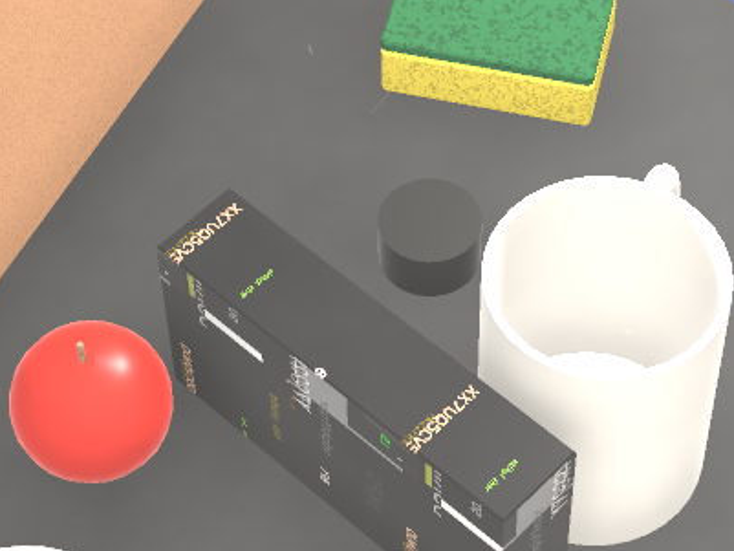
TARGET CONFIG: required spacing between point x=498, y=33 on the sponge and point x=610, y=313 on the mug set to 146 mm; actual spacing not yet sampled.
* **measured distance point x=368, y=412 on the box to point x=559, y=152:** 214 mm
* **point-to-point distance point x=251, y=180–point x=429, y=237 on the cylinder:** 89 mm
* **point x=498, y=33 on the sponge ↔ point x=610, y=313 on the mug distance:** 144 mm
